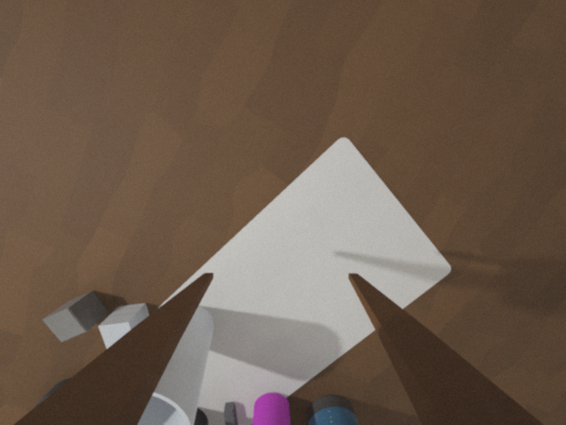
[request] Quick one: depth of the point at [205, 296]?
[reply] The z-distance from the camera to the point at [205, 296] is 0.244 meters.
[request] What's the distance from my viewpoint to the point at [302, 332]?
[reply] The point at [302, 332] sits 0.261 meters from the camera.
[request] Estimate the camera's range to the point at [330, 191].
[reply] The z-distance from the camera to the point at [330, 191] is 0.222 meters.
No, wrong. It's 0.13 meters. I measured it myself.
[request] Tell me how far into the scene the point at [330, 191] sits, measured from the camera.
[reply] The z-distance from the camera to the point at [330, 191] is 0.13 meters.
